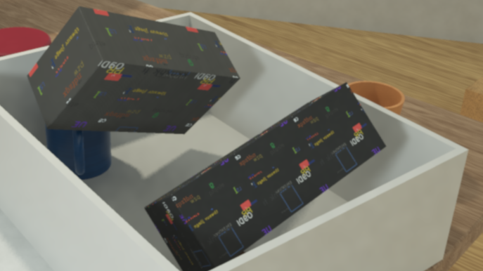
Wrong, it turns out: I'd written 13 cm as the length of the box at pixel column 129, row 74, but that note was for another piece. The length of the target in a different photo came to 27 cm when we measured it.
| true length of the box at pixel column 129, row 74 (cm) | 20.2 |
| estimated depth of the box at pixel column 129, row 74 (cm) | 64.3 |
